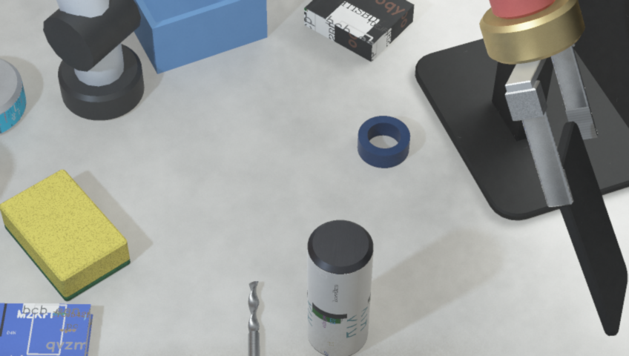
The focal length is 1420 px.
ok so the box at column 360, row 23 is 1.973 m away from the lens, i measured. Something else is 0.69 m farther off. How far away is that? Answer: 2.663 m.
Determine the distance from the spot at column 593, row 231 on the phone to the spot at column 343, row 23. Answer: 0.637 m.
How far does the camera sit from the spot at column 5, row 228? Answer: 1.788 m.
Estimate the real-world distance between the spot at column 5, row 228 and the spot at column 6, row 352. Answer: 0.198 m.
